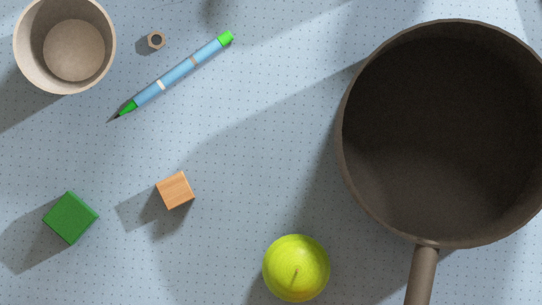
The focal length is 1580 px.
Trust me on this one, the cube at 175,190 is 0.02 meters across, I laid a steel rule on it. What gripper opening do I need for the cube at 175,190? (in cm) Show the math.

Actual size = 2.0 cm (your figure)
No estimate is needed, so the answer is 2.0 cm.
